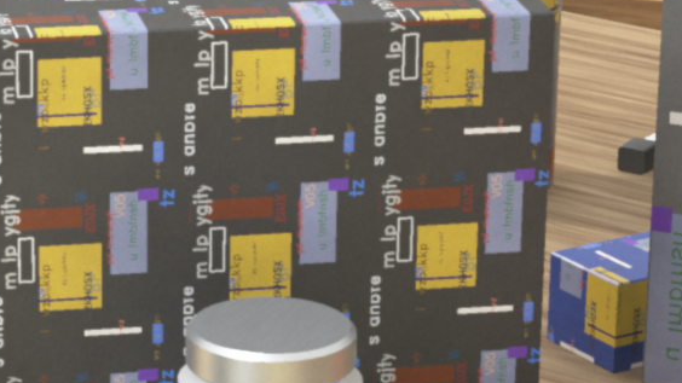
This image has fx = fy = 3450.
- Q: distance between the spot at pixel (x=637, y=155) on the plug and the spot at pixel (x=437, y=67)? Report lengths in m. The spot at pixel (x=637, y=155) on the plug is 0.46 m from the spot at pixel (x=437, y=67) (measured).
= 0.46
